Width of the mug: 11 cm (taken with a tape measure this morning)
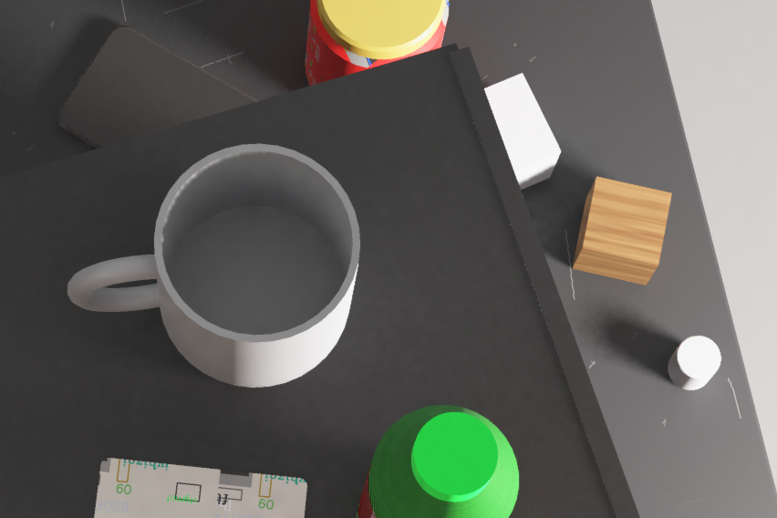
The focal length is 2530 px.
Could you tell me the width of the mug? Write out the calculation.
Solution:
Actual size = 11.0 cm (given)
Answer: 11.0 cm
